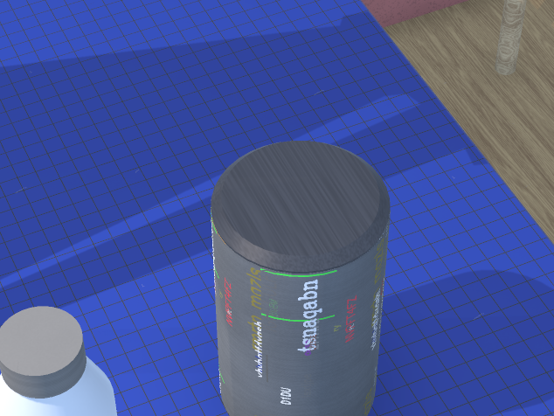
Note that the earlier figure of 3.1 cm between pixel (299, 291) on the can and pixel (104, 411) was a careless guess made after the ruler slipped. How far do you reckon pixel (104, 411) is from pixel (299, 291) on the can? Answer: ~8.2 cm
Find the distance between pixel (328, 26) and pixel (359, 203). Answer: ~27.1 cm
